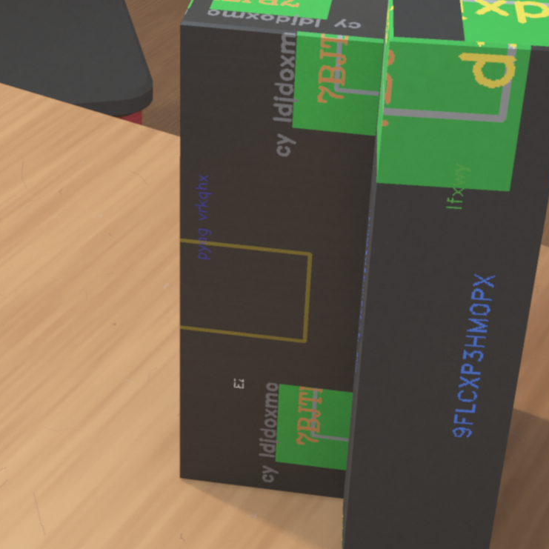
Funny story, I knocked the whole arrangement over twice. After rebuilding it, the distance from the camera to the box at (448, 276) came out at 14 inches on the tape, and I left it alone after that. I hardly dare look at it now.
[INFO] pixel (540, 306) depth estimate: 21.6 inches
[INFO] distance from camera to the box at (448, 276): 14 inches
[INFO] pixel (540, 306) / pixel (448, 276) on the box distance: 7.9 inches
